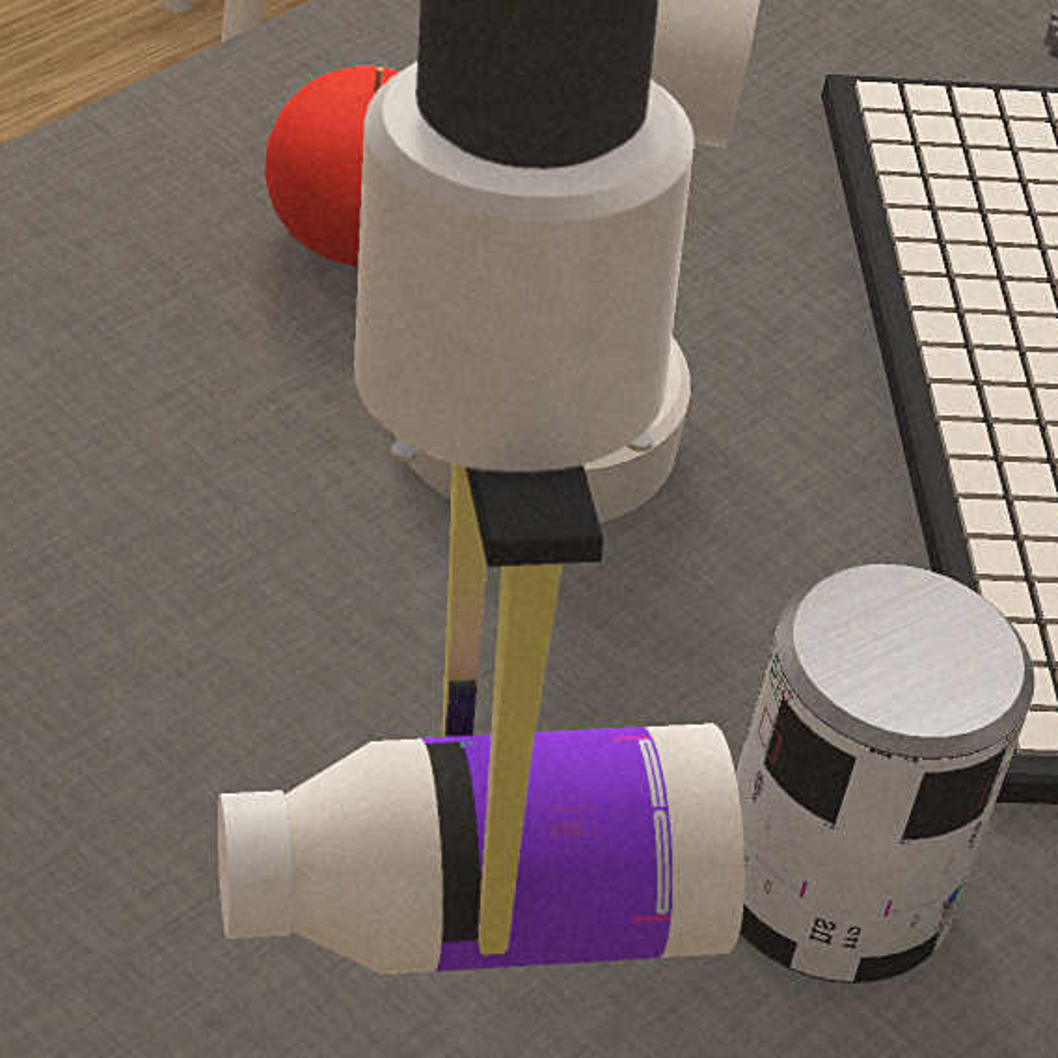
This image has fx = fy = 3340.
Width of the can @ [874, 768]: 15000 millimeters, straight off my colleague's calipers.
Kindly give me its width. 15000 millimeters can't be right. It looks like about 72 millimeters.
